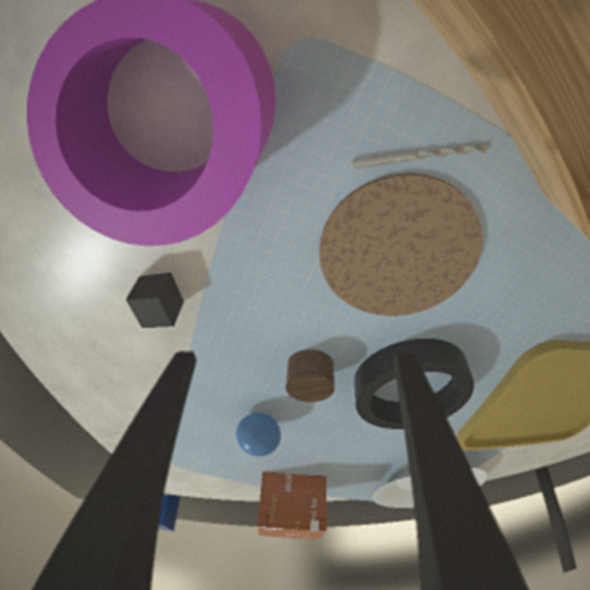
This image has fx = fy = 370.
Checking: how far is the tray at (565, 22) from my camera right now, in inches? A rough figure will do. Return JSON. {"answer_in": 4}
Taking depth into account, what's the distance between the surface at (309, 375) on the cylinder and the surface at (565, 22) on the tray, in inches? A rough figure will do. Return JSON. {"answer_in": 11}
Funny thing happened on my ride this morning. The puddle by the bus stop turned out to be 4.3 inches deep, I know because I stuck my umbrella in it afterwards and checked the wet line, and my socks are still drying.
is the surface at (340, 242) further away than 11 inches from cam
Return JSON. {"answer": false}
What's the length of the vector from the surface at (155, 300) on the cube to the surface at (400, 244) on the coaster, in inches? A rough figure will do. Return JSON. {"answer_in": 6}
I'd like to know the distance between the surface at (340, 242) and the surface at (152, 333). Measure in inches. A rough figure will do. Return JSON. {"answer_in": 7}
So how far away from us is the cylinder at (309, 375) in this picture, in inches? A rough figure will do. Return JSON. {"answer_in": 10}
